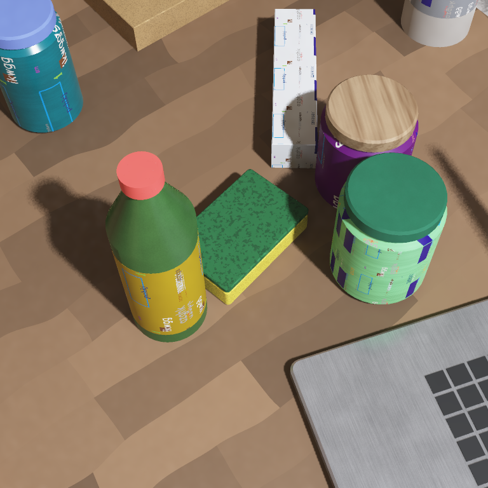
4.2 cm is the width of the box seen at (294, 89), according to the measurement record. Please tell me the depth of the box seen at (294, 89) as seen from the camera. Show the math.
Physical size = 4.2 cm (your figure)
Edge pixels: (273, 88), (316, 88)
Size in the image = 316 − 273 = 43 px
Focal length ≈ 750 px
Distance = focal length × physical size / size in the image = 750 × 4.2 / 43 = 73.3 cm
